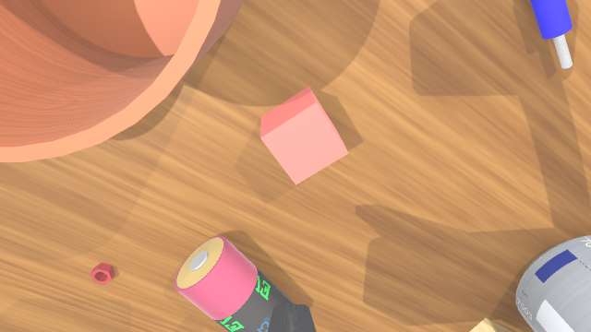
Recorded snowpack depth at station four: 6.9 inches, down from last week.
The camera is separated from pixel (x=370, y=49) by 6.1 inches.
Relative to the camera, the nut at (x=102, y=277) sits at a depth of 7.7 inches.
